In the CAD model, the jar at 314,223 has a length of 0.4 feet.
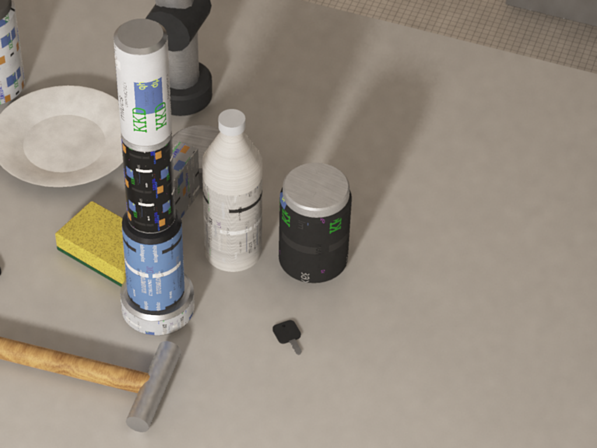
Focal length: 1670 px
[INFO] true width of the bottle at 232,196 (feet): 0.2
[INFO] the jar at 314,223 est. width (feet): 0.2
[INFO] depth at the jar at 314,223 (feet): 5.2
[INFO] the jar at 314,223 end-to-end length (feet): 0.4
